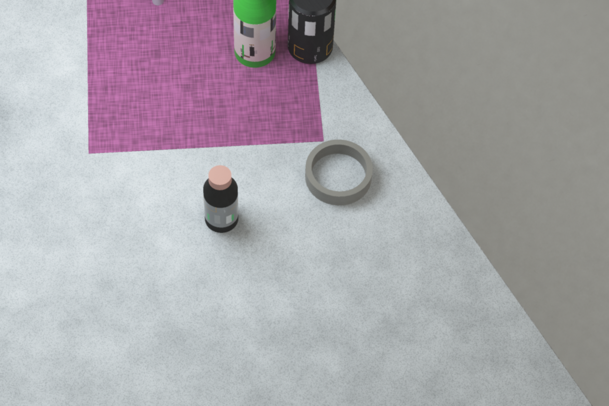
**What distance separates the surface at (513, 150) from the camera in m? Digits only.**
2.93

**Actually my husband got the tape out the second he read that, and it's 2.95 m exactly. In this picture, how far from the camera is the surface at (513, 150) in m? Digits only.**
2.95

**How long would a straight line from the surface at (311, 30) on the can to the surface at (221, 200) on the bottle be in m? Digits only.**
0.3

